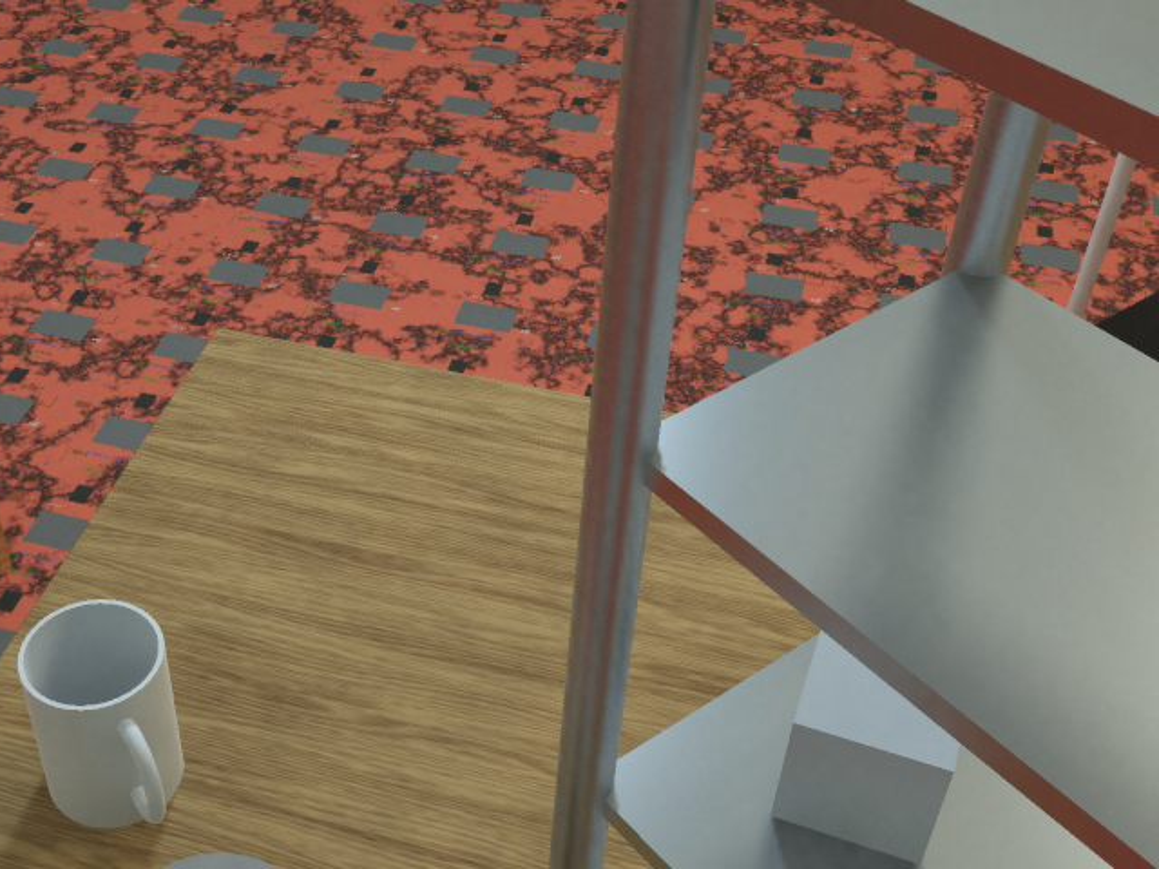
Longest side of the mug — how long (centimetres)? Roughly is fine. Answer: About 13 cm.
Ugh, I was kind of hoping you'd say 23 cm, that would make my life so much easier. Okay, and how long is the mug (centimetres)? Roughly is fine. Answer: About 13 cm.
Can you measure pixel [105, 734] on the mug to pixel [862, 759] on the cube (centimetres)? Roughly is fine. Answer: About 48 cm.
